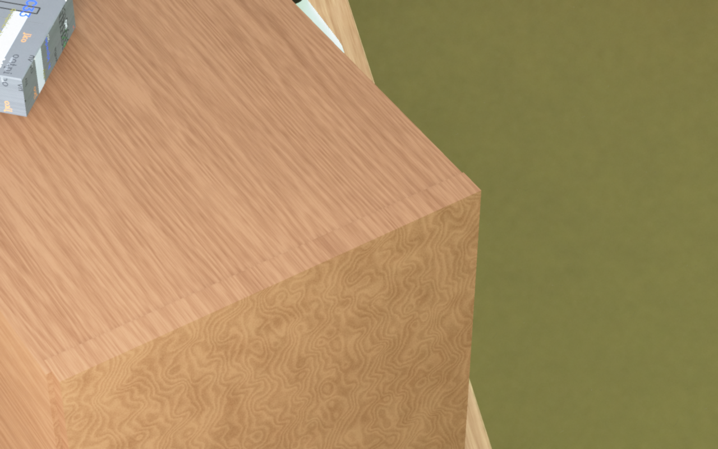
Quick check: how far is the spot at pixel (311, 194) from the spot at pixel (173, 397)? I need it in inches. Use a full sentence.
The segment joining the spot at pixel (311, 194) and the spot at pixel (173, 397) has a length of 5.4 in.
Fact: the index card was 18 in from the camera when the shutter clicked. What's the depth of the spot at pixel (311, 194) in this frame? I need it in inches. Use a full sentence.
In camera coordinates, the spot at pixel (311, 194) has a depth of 47.2 in.
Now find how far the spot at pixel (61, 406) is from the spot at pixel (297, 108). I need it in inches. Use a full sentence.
The 3D distance between the spot at pixel (297, 108) and the spot at pixel (61, 406) comes to 9.5 in.
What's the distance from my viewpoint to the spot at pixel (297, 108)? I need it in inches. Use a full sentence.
In camera coordinates, the spot at pixel (297, 108) has a depth of 49.2 in.
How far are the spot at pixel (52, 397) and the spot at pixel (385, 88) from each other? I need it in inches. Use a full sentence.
A straight line from the spot at pixel (52, 397) to the spot at pixel (385, 88) would be 89.4 in long.
